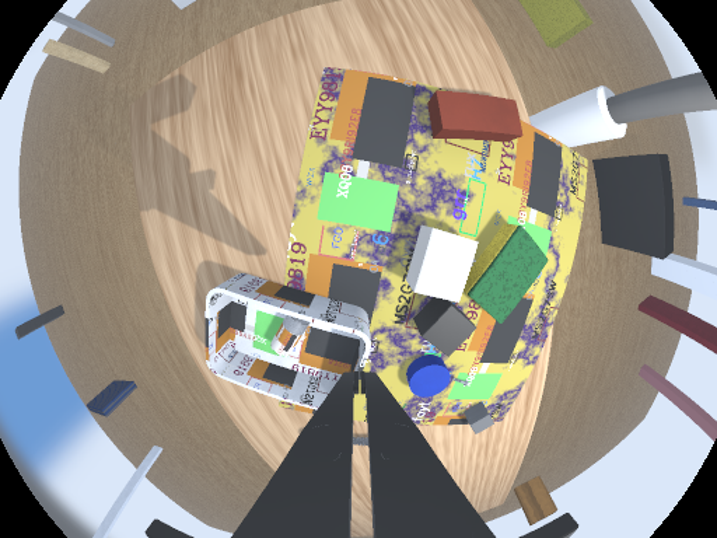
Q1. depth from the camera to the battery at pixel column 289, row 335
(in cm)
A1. 24.6 centimetres or so.

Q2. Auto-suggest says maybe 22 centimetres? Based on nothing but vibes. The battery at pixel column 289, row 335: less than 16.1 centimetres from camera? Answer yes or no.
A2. No

